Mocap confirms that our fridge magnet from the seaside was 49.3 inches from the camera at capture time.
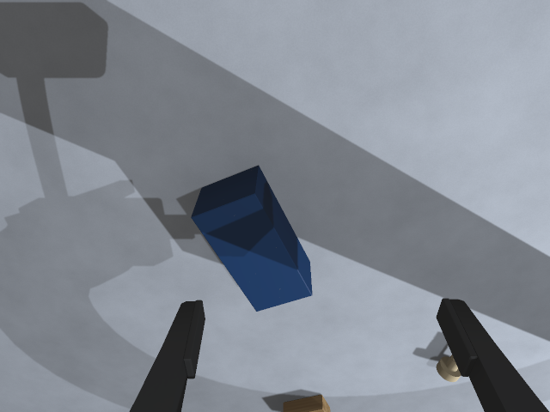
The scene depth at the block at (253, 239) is 10.7 inches.
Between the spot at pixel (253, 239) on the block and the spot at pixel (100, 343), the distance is 9.7 inches.
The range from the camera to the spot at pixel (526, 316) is 14.4 inches.
